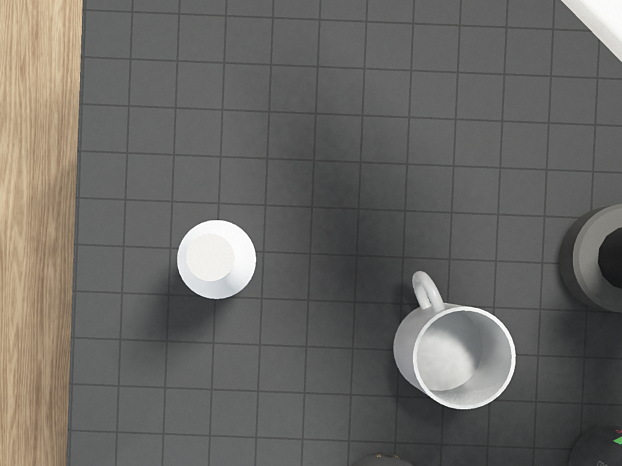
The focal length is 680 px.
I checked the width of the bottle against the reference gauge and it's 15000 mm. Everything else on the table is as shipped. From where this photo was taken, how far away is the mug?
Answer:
656 mm
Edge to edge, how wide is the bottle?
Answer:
15000 mm can't be right. It looks like about 58 mm.
